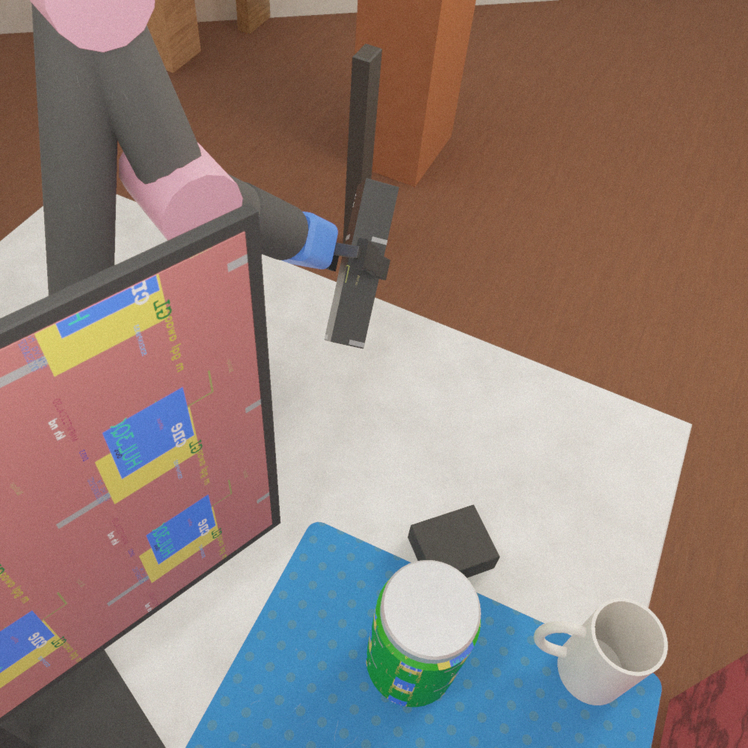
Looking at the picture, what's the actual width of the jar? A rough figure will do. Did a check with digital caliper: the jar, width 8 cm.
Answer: 8 cm.
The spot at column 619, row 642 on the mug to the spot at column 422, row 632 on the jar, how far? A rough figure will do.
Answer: About 23 cm.
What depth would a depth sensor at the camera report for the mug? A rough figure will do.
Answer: About 66 cm.
